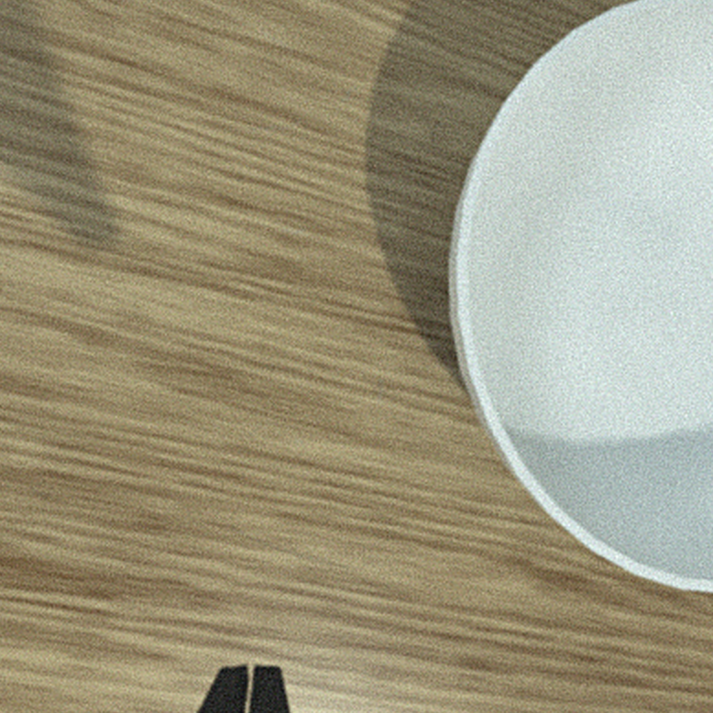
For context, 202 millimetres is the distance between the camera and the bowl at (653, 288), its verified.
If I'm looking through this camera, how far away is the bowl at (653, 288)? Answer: Based on your figure, 202 millimetres.
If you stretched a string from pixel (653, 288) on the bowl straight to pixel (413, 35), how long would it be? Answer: It comes to 102 millimetres.
